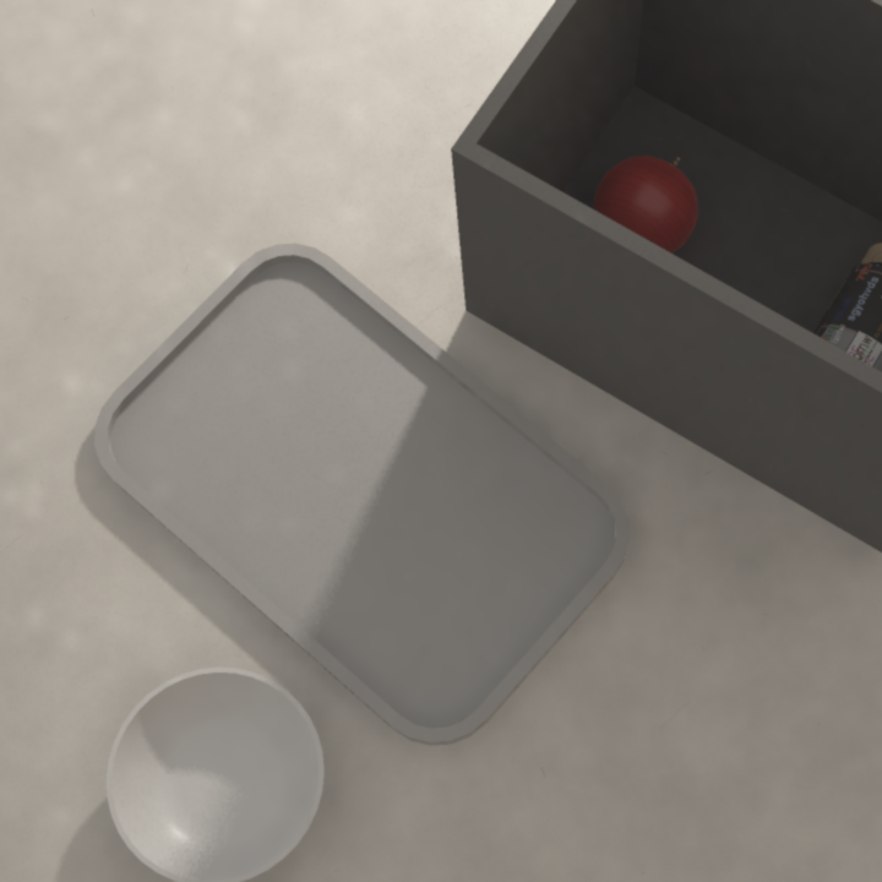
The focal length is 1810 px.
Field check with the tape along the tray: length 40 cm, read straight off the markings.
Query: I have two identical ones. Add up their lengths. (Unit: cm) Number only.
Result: 80
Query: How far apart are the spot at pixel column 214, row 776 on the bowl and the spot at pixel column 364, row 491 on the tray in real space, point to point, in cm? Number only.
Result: 24.9
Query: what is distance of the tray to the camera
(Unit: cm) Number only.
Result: 144.2
